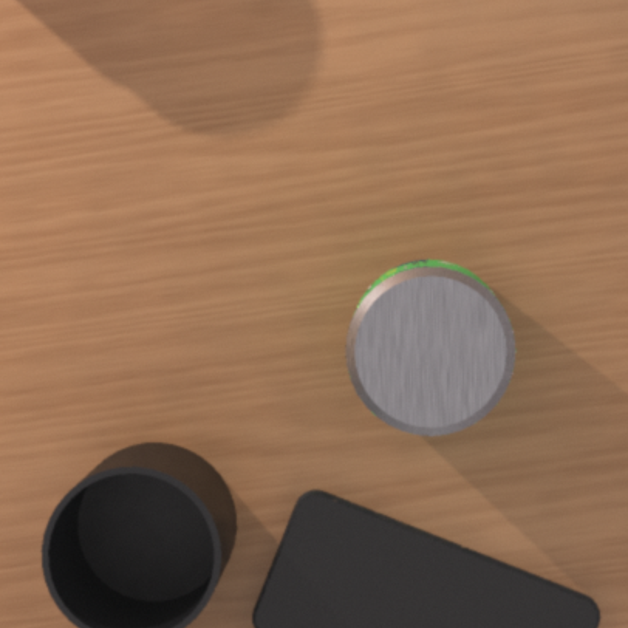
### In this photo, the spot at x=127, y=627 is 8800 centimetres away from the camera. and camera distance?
About 121 centimetres, going by the photo. Is 8800 centimetres a typo?

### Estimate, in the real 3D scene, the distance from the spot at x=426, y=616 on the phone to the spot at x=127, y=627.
Roughly 15 centimetres

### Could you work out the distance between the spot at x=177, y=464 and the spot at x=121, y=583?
Roughly 10 centimetres

